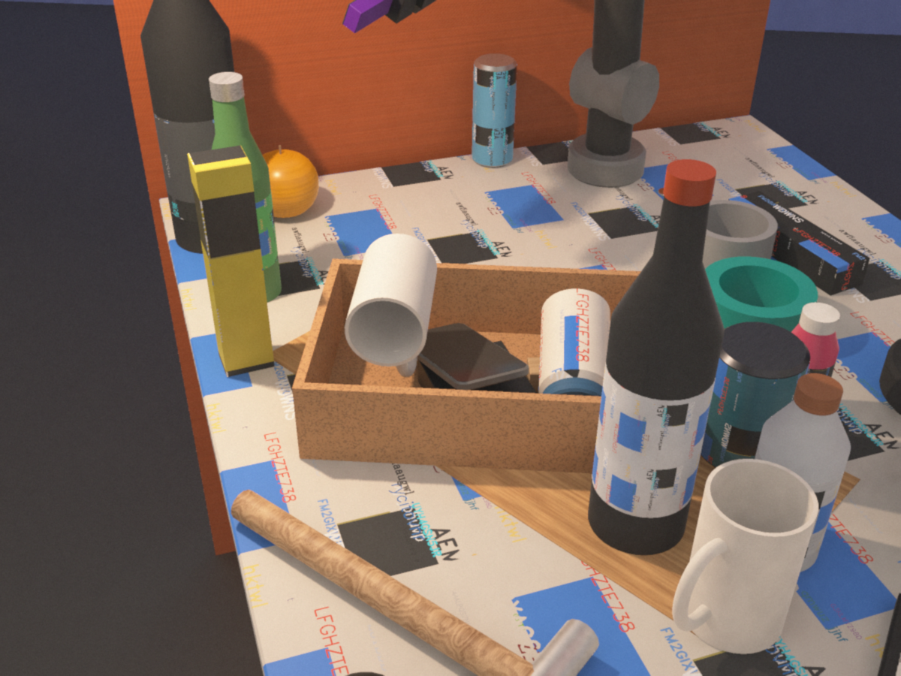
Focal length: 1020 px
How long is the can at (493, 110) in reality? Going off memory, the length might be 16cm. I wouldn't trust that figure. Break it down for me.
Depth ≈ 127.0 cm
Edges: (491, 167), (496, 53)
Apparent span = sqrt((496 - 491)^2 + (167 - 53)^2) = 114 px
Real span = depth * apparent span / focal length = 127.0 * 114 / 1020 = 14.2 cm
